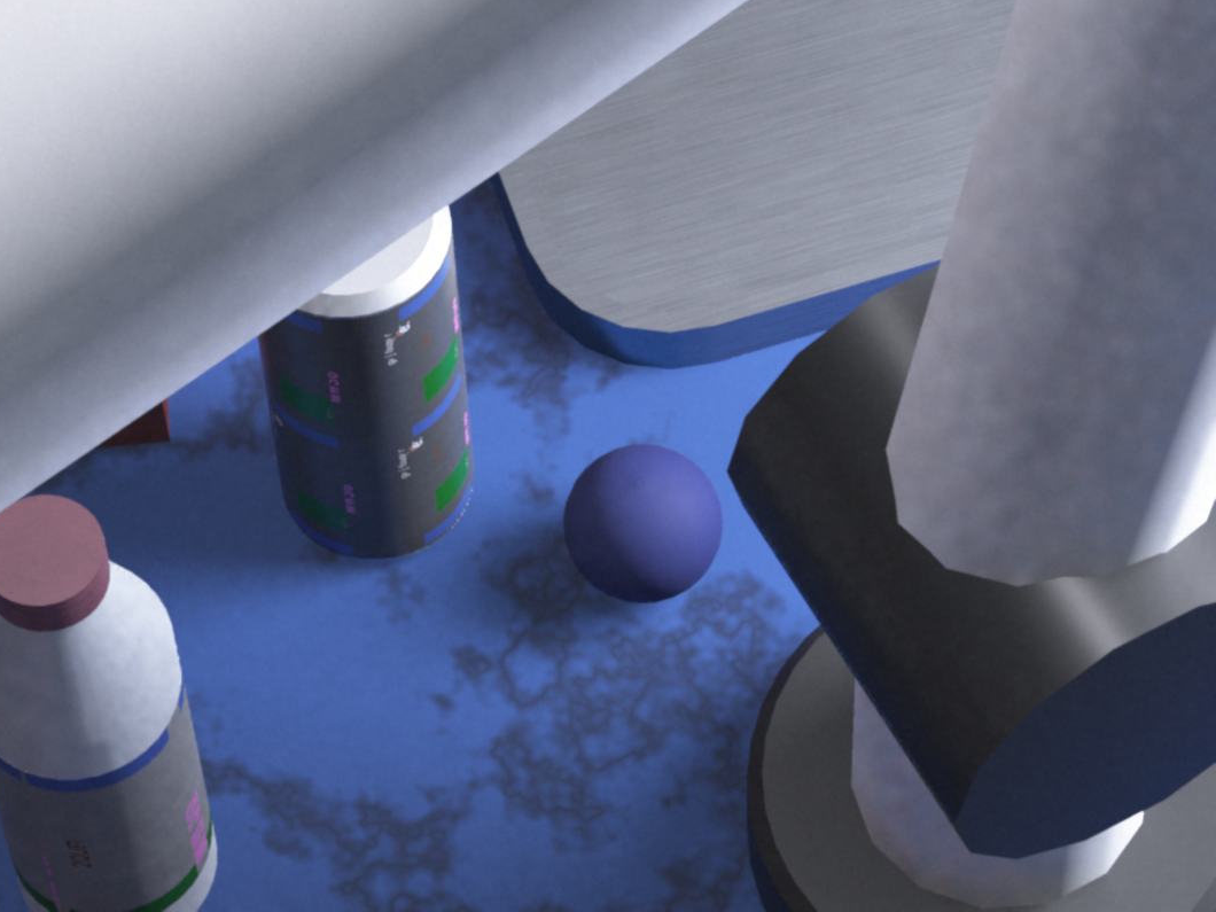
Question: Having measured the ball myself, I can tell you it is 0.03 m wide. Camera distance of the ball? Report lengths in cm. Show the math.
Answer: Real size = 3.0 cm (given)
Edge pixels: (563, 523), (722, 523)
Size in the image = 722 - 563 = 159 px
Focal length ≈ 5150 px
Depth = focal length * real size / size in the image = 5150 * 3.0 / 159 = 97.2 cm
